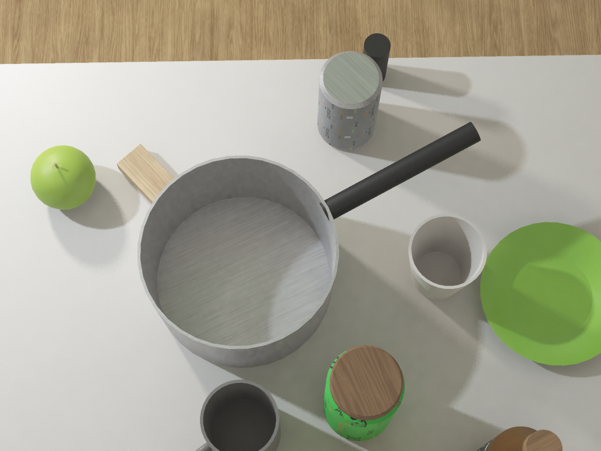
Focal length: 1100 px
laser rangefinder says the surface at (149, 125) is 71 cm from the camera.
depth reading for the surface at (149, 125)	71 cm
